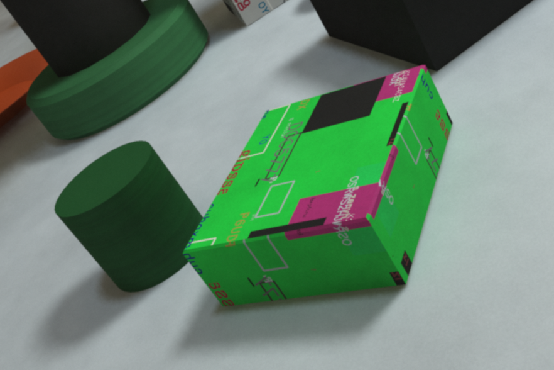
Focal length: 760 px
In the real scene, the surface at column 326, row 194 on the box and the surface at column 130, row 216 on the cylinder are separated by 0.09m, point to point.
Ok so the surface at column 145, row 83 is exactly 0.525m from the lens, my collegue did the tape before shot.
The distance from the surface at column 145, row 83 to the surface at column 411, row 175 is 0.298m.
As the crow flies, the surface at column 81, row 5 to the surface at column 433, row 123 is 0.315m.
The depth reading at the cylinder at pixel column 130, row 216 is 0.317m.
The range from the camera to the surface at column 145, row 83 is 0.525m.
